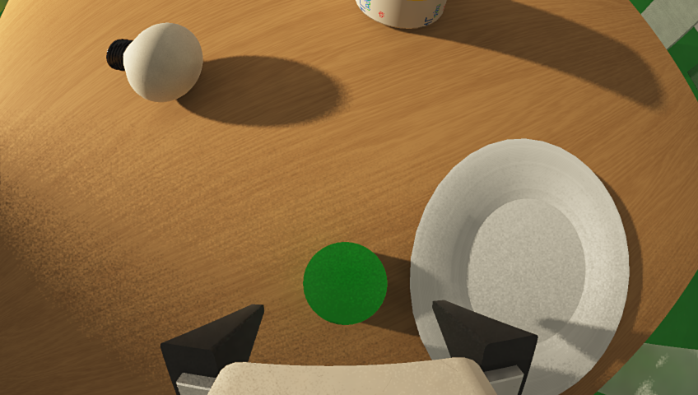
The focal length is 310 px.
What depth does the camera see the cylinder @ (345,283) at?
5.8 in.
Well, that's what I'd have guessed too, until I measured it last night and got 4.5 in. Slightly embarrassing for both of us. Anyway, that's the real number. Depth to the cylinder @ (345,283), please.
4.5 in.
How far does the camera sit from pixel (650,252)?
5.3 in.
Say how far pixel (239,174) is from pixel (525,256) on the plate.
5.7 in.
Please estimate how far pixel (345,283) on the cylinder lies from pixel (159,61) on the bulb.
5.2 in.
